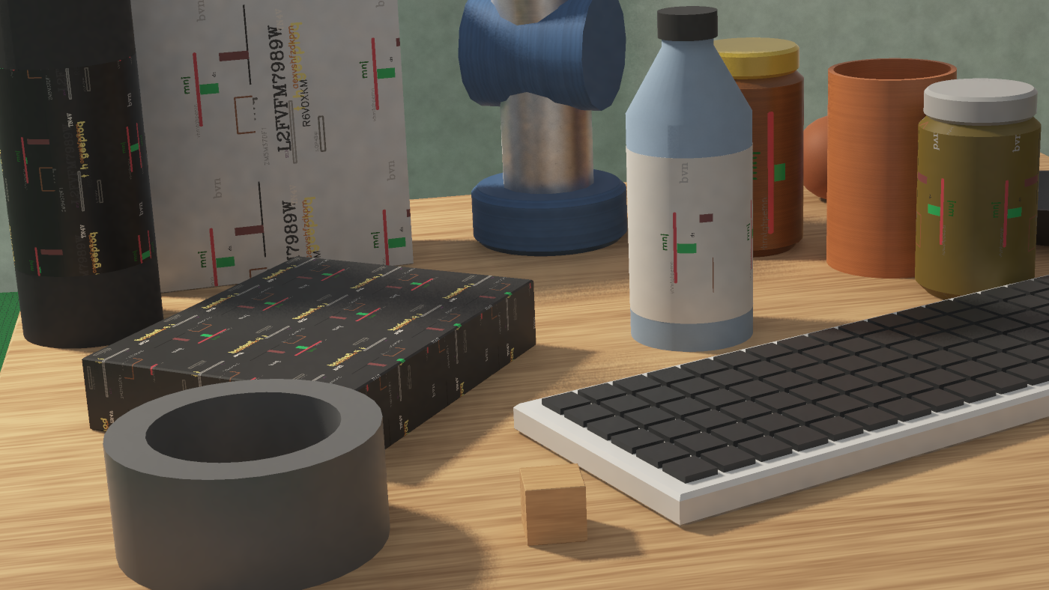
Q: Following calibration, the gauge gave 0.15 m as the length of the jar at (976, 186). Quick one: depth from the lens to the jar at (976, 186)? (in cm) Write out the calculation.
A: Real size = 15.0 cm, as given
Opposite edges: (975, 292), (980, 79)
Size in pixels = √((980 - 975)² + (292 - 79)²) = 213 px
Focal length ≈ 1800 px
Depth = focal length · real size / size in pixels = 1800 · 15.0 / 213 = 126.8 cm
